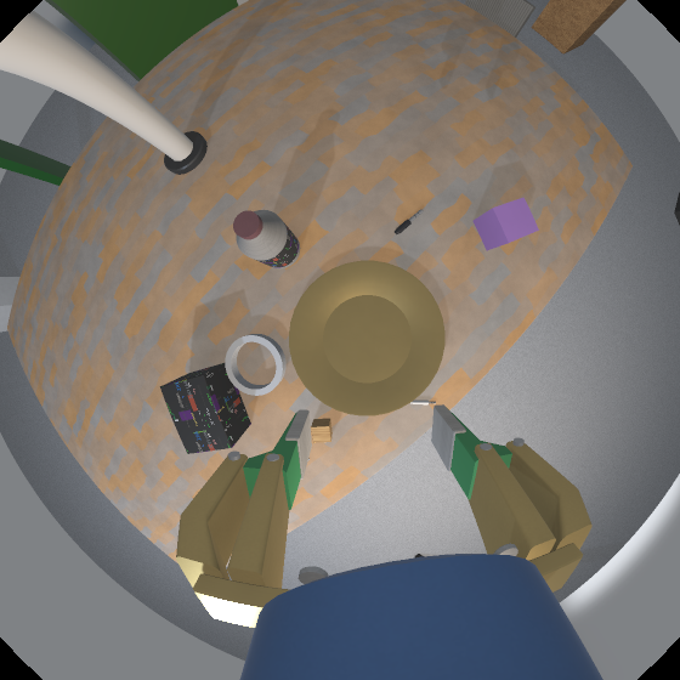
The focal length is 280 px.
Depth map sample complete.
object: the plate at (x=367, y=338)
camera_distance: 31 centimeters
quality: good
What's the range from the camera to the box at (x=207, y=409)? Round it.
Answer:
26 centimeters
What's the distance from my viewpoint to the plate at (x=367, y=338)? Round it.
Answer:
31 centimeters
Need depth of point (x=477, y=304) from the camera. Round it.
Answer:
30 centimeters
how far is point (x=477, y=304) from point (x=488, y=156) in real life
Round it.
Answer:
20 centimeters
